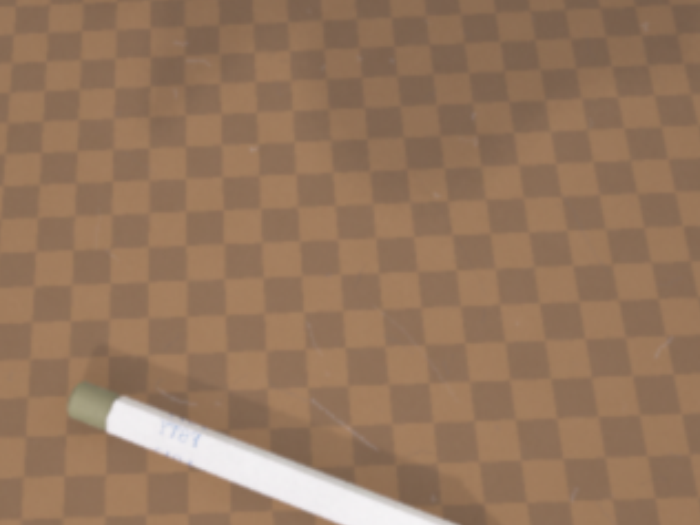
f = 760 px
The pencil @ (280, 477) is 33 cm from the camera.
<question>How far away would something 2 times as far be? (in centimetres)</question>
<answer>66 cm.</answer>
